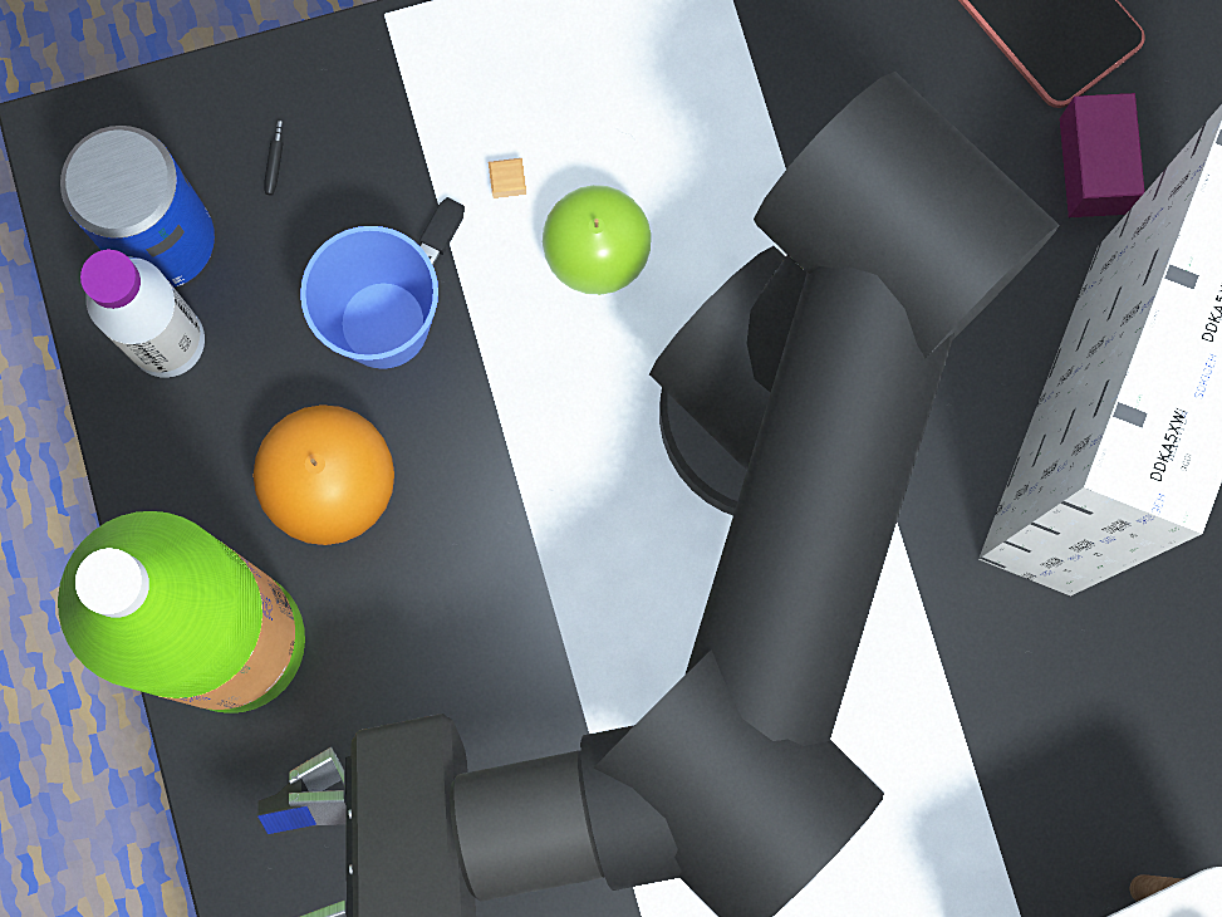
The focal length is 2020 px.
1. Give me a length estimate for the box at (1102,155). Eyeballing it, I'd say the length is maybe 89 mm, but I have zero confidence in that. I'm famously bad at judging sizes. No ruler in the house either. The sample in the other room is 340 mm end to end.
approximately 73 mm
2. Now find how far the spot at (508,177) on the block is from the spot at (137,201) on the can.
approximately 235 mm
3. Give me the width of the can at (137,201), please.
approximately 62 mm
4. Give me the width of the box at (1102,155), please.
approximately 45 mm
